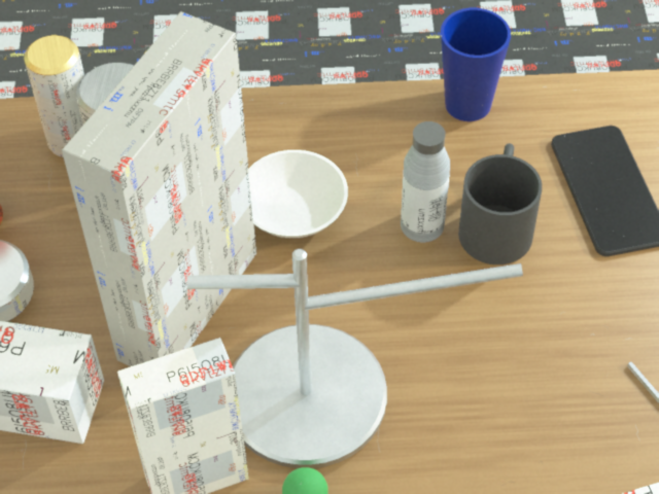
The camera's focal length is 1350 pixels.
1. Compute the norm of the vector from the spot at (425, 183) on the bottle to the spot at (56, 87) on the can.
They're about 374 mm apart.
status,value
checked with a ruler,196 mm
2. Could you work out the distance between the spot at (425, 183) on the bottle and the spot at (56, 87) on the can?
I get 196 mm.
